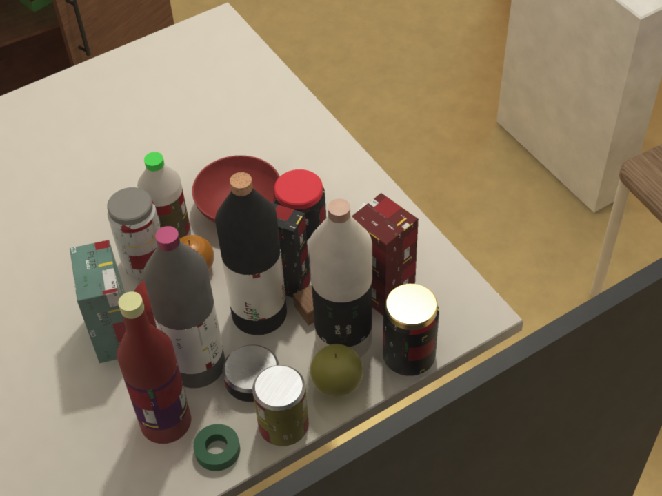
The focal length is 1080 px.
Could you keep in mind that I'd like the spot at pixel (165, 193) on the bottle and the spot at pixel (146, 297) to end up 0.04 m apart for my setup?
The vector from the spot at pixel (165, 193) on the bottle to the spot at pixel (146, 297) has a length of 0.17 m.
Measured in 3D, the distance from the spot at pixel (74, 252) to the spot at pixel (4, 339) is 0.22 m.
